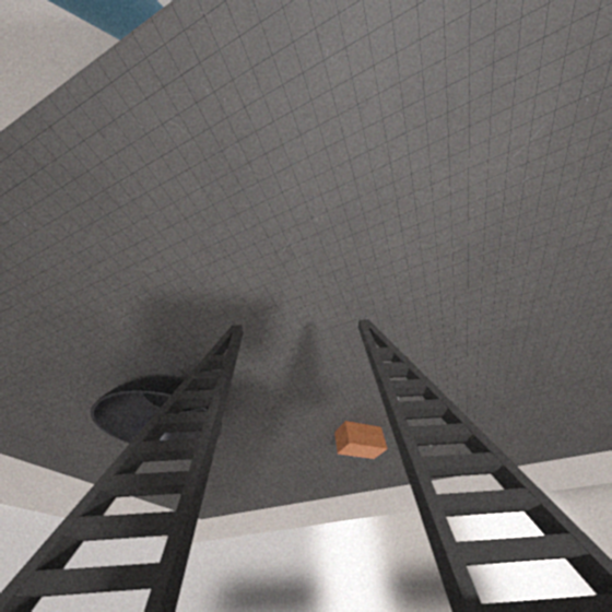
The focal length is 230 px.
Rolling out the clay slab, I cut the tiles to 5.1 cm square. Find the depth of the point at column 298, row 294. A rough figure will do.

Roughly 19 cm.

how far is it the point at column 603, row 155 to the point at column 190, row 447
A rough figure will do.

Estimated: 26 cm.

